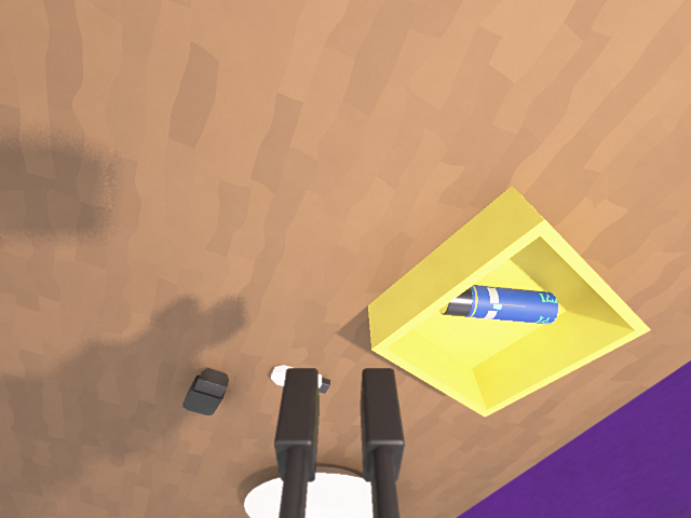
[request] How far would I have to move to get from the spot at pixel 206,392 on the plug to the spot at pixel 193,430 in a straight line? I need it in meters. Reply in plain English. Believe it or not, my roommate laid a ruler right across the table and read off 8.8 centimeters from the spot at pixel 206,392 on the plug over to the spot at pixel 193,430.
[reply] It's 0.088 meters, as stated.
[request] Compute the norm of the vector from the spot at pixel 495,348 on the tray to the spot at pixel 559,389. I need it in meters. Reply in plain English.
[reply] I get 0.09 meters.
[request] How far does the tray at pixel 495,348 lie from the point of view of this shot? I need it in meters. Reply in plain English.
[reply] That's 0.27 meters.
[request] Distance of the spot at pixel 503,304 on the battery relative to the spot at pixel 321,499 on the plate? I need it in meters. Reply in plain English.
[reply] Straight line: 0.346 meters.
